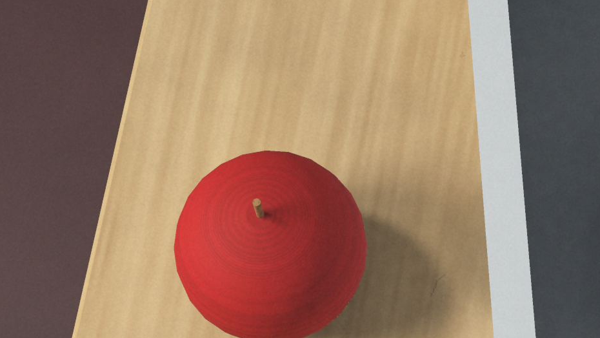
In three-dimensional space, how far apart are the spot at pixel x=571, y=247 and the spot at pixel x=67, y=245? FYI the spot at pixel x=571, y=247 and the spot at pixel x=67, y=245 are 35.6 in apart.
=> 35.6 in.
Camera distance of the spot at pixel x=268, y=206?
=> 31.1 in.
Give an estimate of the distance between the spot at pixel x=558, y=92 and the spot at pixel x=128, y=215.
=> 5.9 in.
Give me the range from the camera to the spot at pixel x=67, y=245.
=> 67 in.
